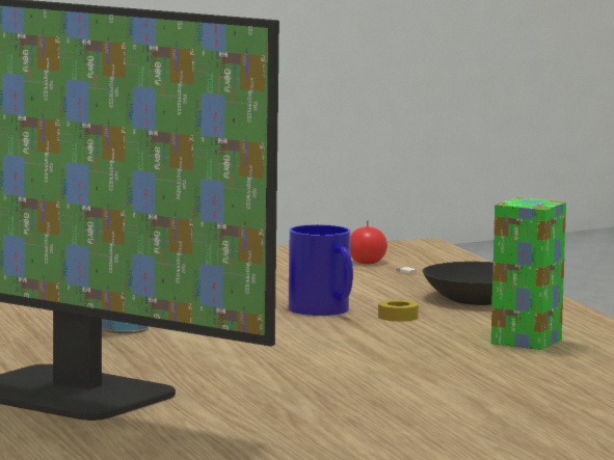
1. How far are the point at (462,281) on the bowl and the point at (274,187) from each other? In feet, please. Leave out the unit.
2.6
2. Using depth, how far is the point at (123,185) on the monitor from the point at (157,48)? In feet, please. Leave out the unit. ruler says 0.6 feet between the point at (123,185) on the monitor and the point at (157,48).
0.6
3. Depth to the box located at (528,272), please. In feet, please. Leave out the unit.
11.9
